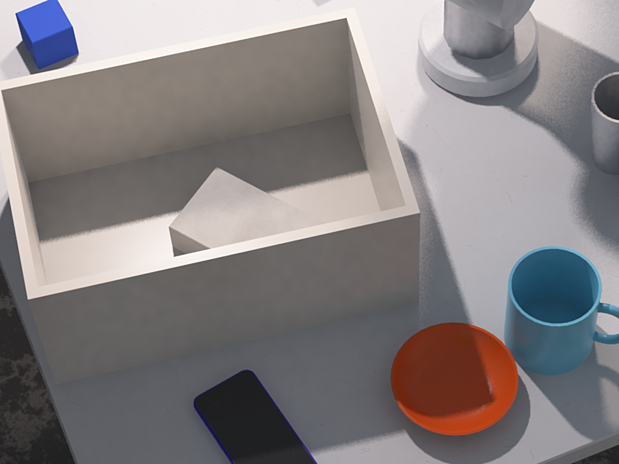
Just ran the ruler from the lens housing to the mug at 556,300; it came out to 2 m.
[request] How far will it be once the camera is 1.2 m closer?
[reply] 0.8 m
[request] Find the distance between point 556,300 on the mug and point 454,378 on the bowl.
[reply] about 0.14 m
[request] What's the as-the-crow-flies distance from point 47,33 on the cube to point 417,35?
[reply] about 0.42 m
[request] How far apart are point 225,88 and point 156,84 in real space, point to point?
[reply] about 0.08 m
